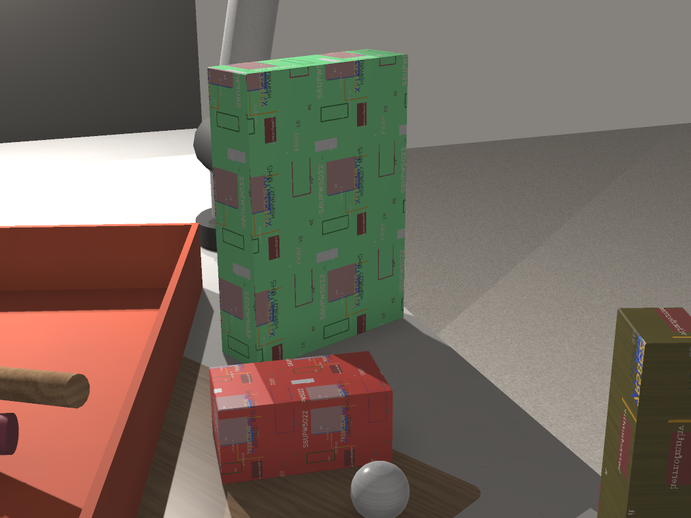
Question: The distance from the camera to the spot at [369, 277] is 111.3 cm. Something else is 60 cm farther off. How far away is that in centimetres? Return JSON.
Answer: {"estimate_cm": 171.3}

